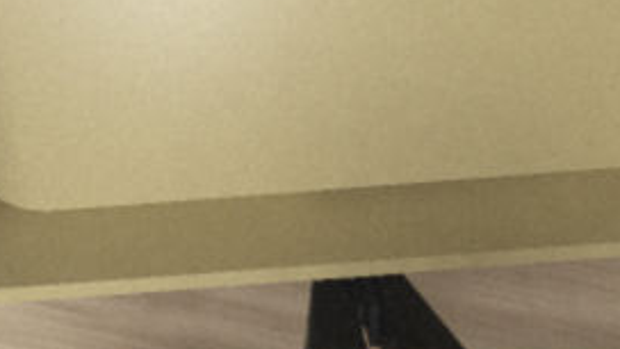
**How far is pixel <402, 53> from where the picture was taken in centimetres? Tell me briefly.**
Estimated at 15.2 cm.

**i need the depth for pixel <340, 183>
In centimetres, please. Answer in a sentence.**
The camera is 15.9 cm from pixel <340, 183>.

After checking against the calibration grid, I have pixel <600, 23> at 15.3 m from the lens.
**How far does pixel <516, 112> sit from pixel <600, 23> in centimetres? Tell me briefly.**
approx 2.5 cm

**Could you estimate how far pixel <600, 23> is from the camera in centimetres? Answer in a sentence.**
Roughly 15.3 cm. The 15.3 m figure must have the wrong number or unit.

